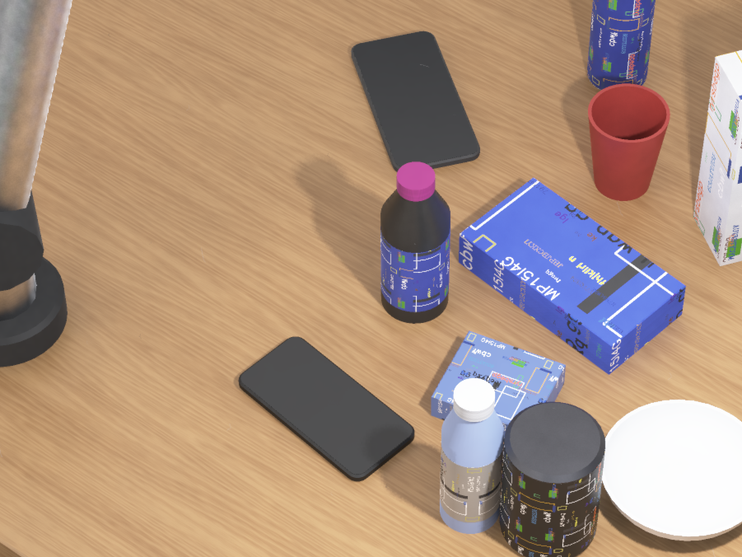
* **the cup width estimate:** 0.06 metres
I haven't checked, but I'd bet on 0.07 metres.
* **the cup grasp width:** 0.06 metres
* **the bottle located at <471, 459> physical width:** 0.05 metres
